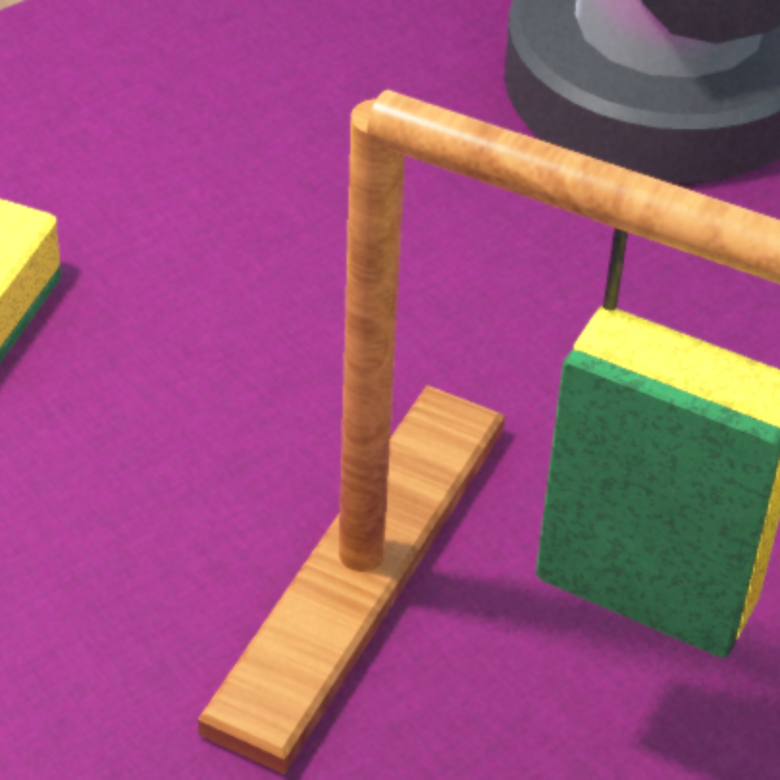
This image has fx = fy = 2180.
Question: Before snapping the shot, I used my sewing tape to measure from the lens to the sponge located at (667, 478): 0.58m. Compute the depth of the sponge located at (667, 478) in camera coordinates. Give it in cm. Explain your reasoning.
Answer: Depth = 58.0 cm (from the question)
There's nothing to calculate: the depth is 58.0 cm.
